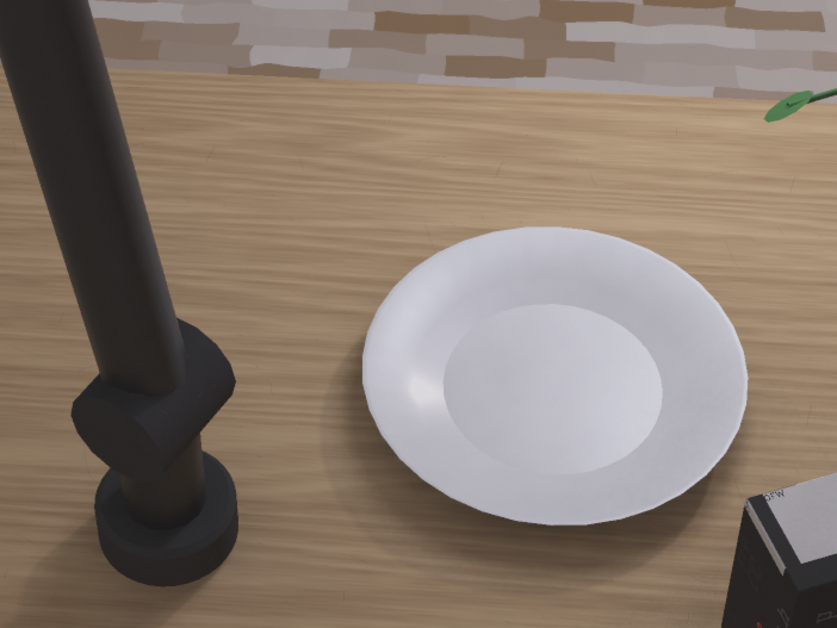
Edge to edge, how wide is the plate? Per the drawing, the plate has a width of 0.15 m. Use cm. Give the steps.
Real size = 15.0 cm, as given
So the width is 15.0 cm.
